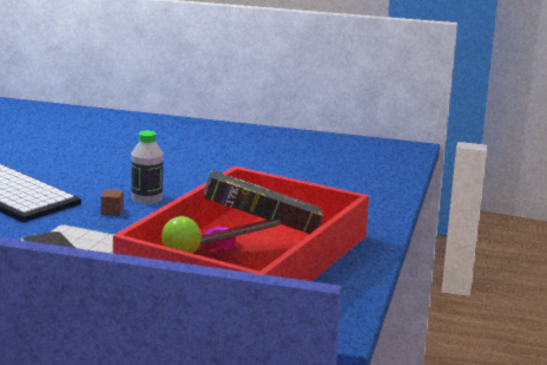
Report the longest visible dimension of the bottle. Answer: Around 0.13 meters, longest side.
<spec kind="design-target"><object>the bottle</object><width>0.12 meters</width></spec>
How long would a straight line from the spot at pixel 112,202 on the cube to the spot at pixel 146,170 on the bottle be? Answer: My estimate is 0.09 meters.
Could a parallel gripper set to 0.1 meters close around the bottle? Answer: yes
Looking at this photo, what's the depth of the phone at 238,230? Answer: Roughly 1.87 meters.
